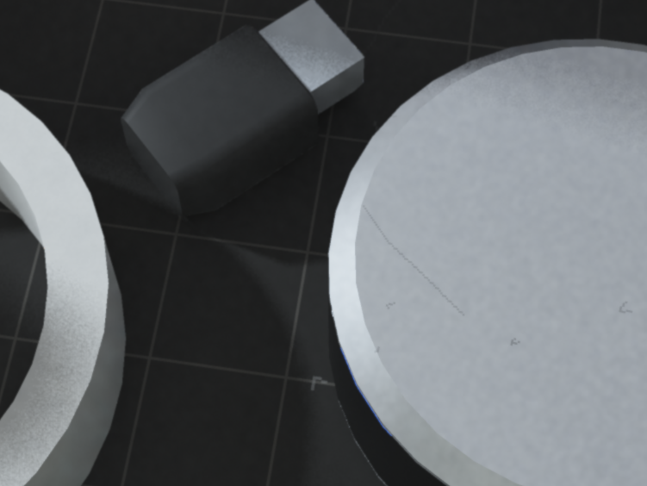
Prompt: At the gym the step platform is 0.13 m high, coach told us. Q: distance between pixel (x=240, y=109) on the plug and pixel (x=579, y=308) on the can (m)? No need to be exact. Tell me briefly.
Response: They're about 0.07 m apart.

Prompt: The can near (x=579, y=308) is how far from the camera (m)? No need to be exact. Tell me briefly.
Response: I'd say 0.23 m.

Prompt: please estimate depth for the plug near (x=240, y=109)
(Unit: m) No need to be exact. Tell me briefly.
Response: Approximately 0.27 m.

